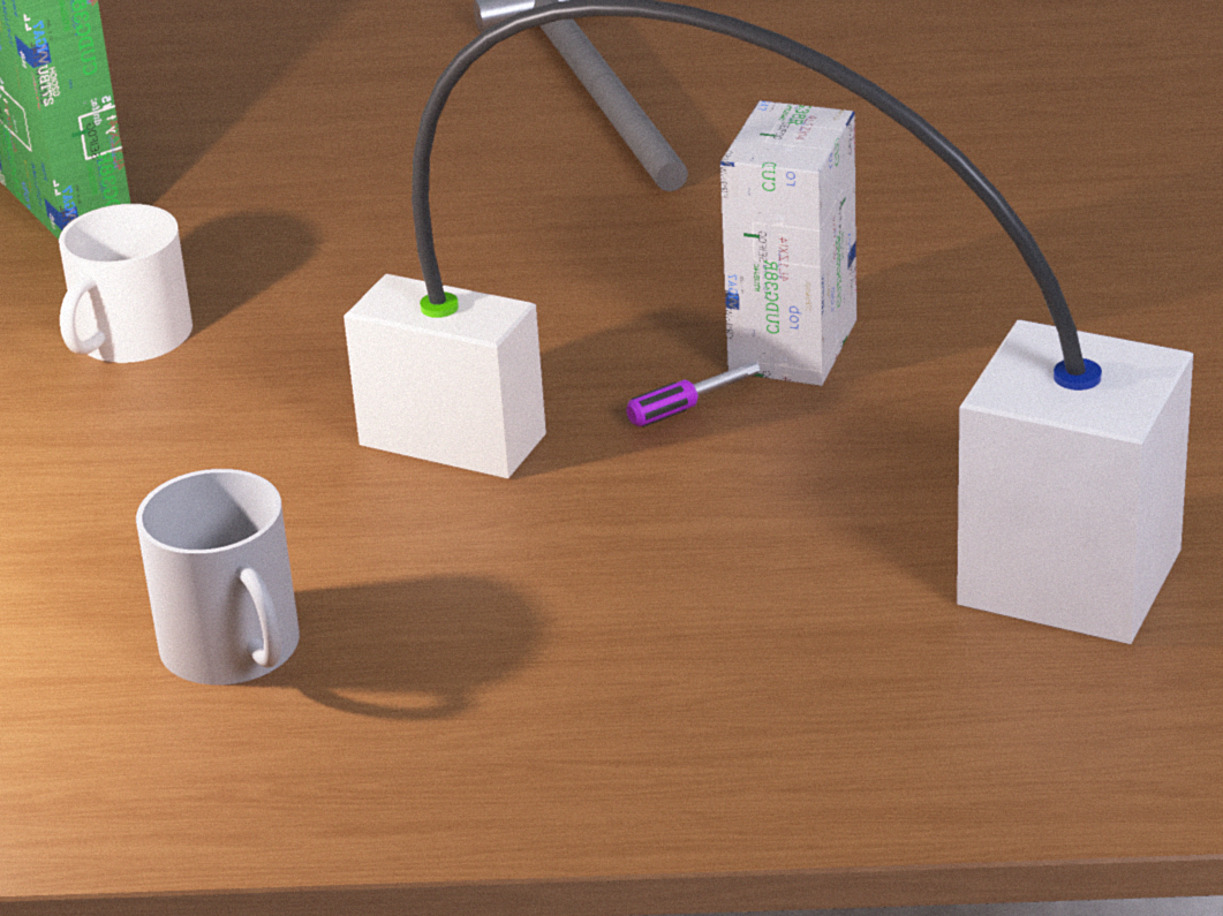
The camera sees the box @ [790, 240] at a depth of 198 cm.
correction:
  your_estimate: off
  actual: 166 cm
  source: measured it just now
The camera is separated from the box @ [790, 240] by 166 cm.
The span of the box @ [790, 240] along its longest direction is 15 cm.
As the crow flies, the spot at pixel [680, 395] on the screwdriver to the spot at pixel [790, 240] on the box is 10 cm.
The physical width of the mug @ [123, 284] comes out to 7 cm.
